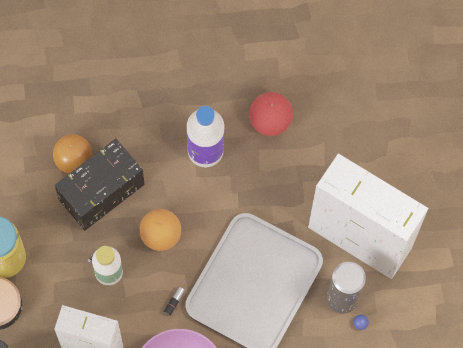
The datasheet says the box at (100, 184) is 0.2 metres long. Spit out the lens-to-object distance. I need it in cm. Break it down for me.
True span: about 20.0 cm (as stated)
Endpoints: (67, 209), (133, 158)
Span in the image = sqrt((133 - 67)^2 + (209 - 158)^2) = 83 px
Focal length: about 1610 px
Depth = focal length * true span / span in the image = 1610 * 20.0 / 83 = 388.0 cm
